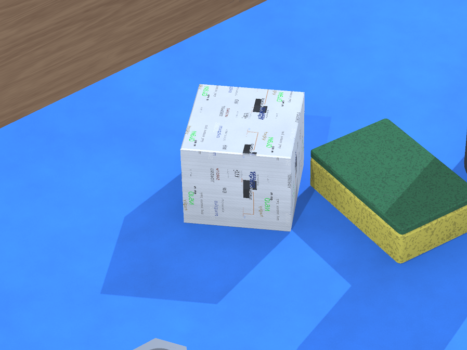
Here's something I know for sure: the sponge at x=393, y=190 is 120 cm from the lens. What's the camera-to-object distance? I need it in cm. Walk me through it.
Depth = 120.0 cm (your figure)
No estimate is needed, so the answer is 120.0 cm.
